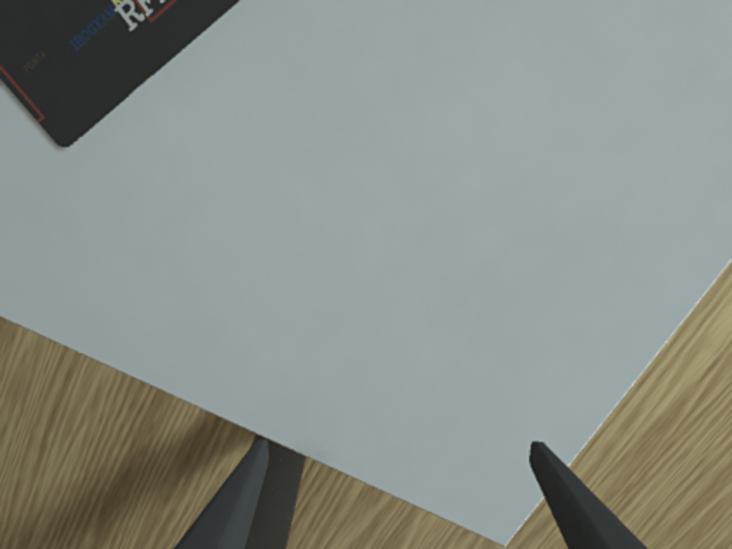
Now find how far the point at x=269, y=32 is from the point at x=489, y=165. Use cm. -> Just about 7.7cm.
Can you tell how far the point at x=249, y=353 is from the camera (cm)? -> Roughly 17.3cm.
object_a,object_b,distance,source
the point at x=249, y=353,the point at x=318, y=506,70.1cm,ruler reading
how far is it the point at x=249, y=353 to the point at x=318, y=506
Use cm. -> 70.1cm
